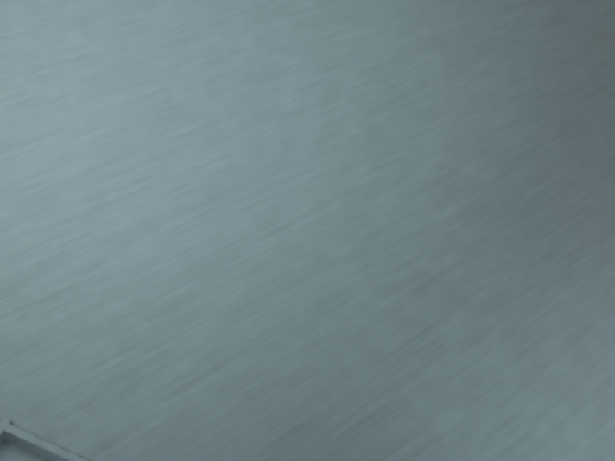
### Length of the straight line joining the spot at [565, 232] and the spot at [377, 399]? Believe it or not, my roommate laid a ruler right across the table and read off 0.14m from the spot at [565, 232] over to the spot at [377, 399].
0.14m

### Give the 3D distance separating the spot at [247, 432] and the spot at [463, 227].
0.149m

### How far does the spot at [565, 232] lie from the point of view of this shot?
0.43m

